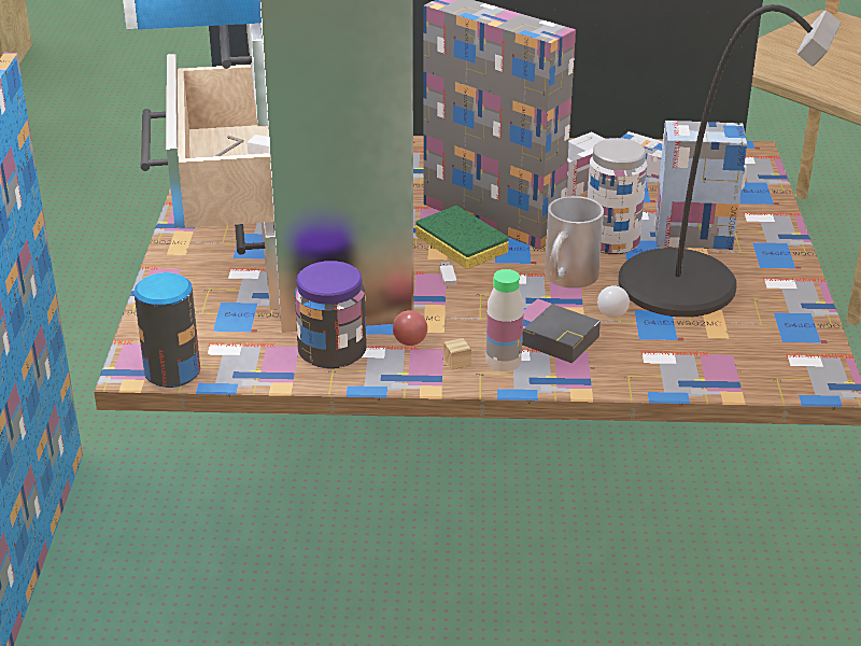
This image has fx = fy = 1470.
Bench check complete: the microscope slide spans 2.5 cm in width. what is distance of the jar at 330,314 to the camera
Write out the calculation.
Real span ≈ 8.1 cm
Endpoints: (296, 314), (365, 314)
Apparent span = 365 − 296 = 69 px
Distance from the camera = focal length × real span ÷ apparent span = 1470 × 8.1 ÷ 69 = 172.6 cm
